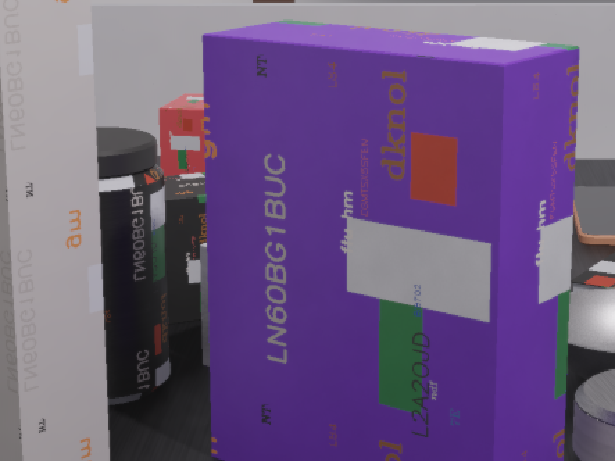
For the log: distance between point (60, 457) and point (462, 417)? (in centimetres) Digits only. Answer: 19.5
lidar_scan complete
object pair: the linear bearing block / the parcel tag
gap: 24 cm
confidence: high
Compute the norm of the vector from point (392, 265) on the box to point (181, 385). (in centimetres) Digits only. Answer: 23.3
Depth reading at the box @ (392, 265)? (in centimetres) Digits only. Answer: 67.3
